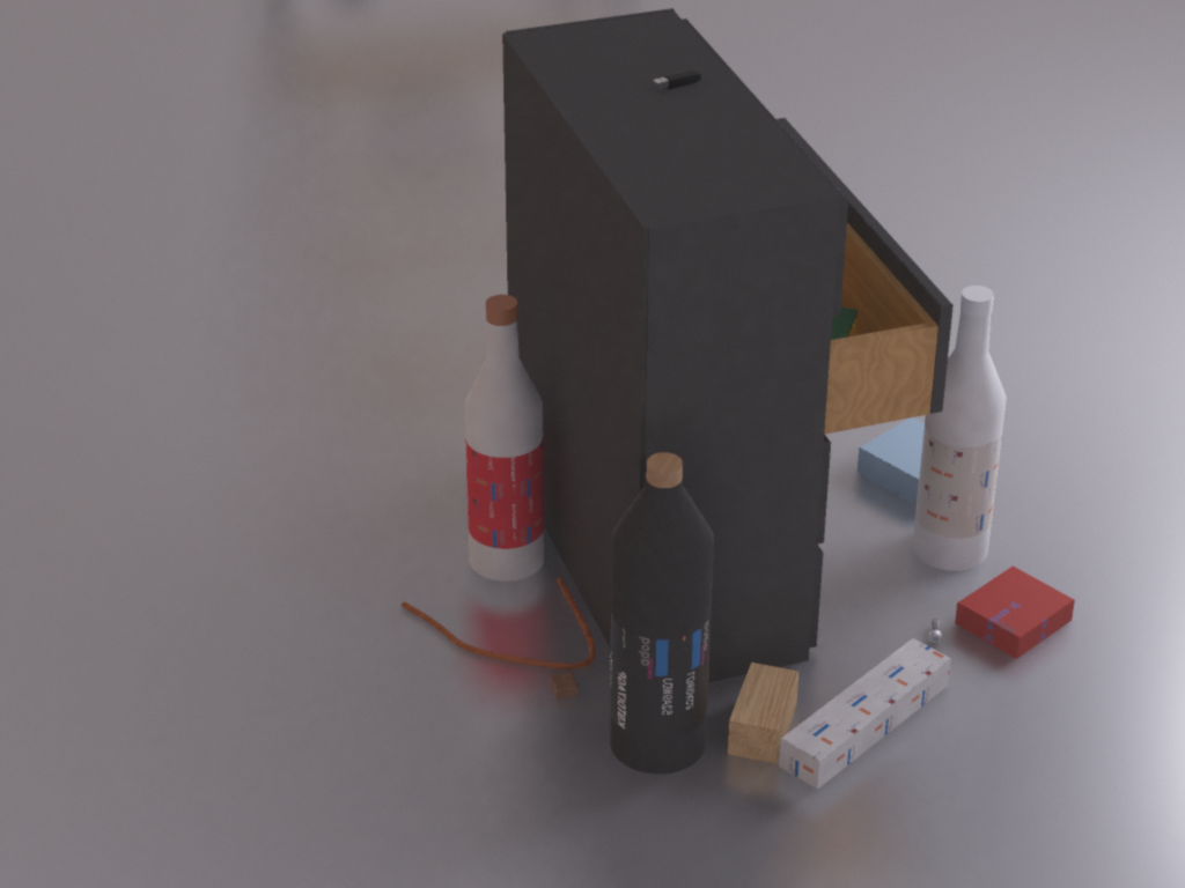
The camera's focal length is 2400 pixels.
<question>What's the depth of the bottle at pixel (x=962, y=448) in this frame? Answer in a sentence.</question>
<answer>The camera sees the bottle at pixel (x=962, y=448) at a depth of 2.33 metres.</answer>
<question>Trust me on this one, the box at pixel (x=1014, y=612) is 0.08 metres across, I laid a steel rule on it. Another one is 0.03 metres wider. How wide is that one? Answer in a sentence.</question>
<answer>That comes to 0.11 metres.</answer>
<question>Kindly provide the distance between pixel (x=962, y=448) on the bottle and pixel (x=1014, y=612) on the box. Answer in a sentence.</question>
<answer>Taking depth into account, pixel (x=962, y=448) on the bottle and pixel (x=1014, y=612) on the box are 0.16 metres apart.</answer>
